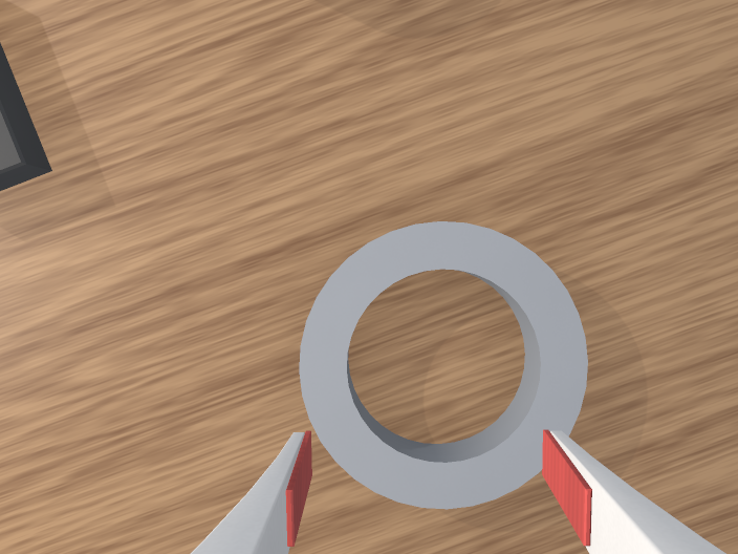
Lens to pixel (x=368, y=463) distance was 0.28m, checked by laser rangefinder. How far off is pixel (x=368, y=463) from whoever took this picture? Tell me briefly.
The distance between the lens and pixel (x=368, y=463) is 0.28m.
